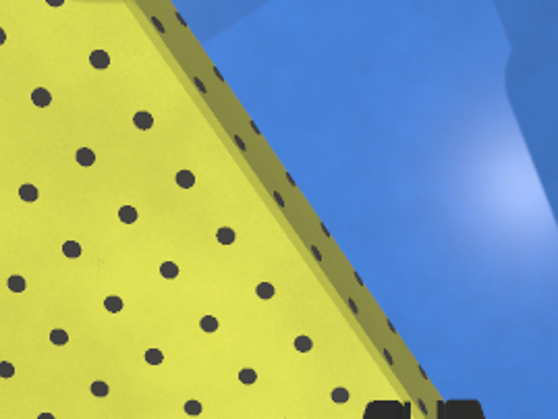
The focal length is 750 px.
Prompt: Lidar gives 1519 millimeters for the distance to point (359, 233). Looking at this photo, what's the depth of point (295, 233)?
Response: 307 millimeters.

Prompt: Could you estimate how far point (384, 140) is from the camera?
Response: It's 1447 millimeters away.

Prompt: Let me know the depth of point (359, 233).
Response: The camera is 1519 millimeters from point (359, 233).

